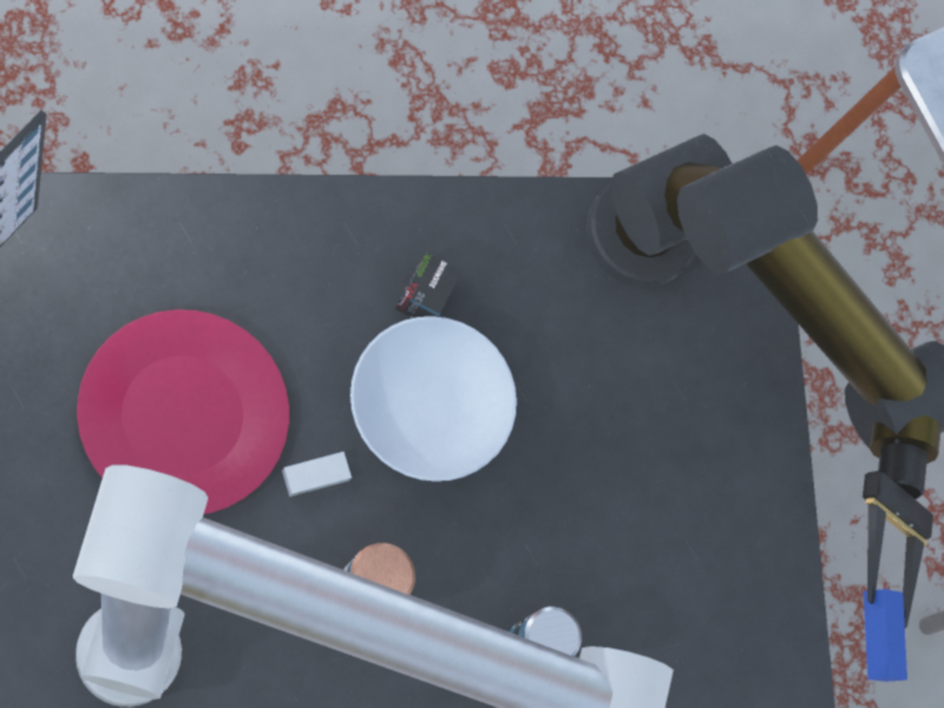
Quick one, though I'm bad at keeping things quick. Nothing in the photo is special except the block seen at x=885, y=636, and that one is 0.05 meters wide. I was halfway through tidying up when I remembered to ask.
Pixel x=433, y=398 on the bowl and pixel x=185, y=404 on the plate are 0.32 meters apart.
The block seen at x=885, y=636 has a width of 0.05 meters.
